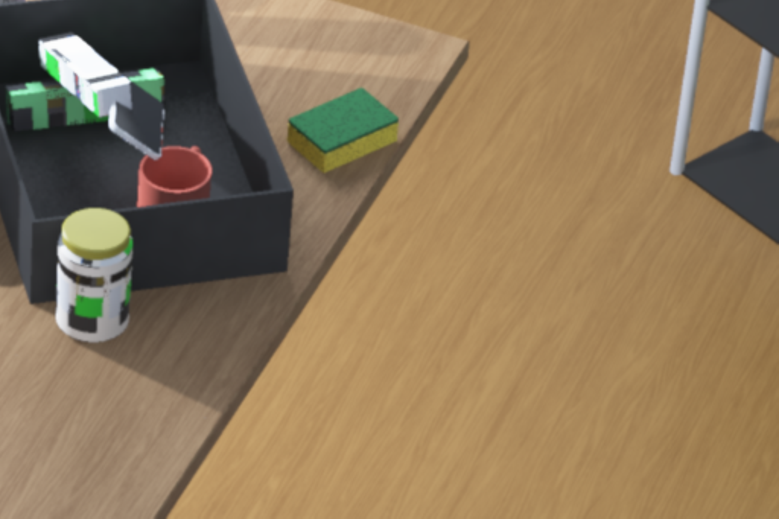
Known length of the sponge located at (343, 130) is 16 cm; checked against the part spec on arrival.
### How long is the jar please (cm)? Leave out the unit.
20

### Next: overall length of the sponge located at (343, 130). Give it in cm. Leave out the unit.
16

